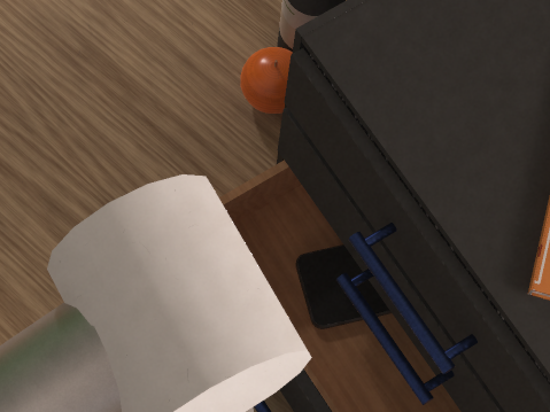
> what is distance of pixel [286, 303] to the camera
It's roughly 1277 millimeters from the lens.
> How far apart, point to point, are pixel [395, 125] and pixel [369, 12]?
They're about 98 millimeters apart.
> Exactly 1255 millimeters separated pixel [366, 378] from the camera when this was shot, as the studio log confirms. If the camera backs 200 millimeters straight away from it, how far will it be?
Going by the figure you gave, it's 1455 millimeters.
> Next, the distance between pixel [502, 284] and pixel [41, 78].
574 millimeters
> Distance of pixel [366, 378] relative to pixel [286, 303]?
101 millimeters
